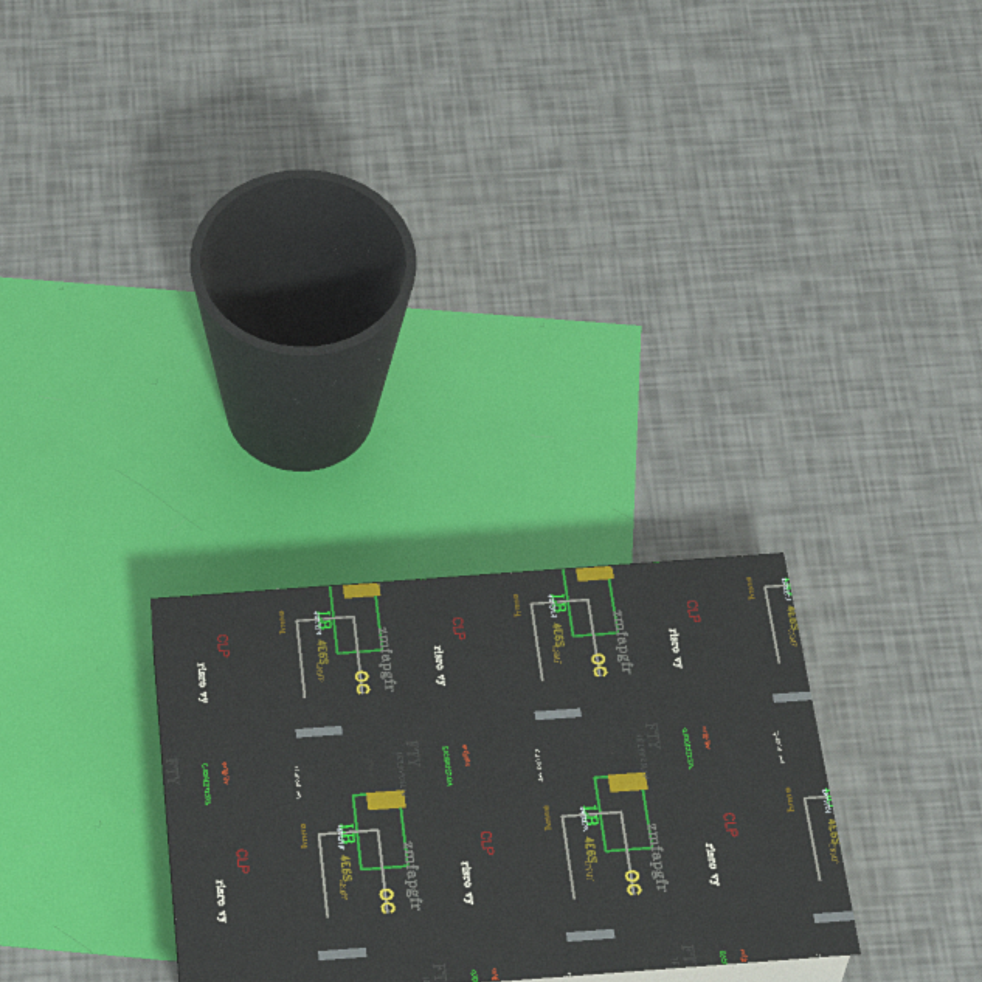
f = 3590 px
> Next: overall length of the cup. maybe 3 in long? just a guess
About 4 in
